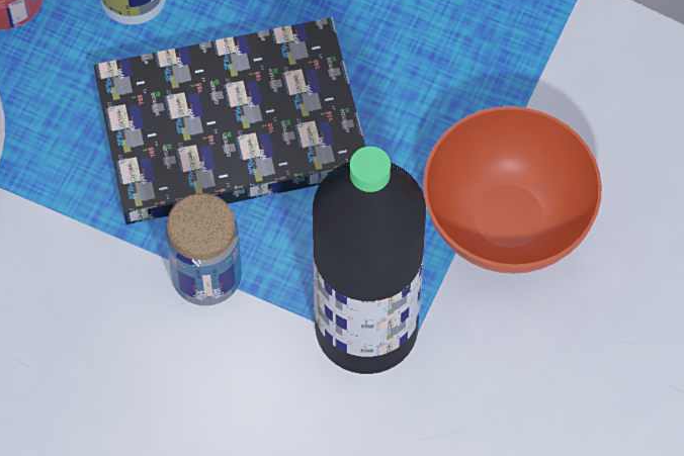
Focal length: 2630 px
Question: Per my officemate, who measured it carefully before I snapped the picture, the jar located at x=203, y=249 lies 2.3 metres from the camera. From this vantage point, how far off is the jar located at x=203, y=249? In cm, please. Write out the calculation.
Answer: Depth = 230.0 cm (your figure)
There's nothing to calculate: the depth is 230.0 cm.
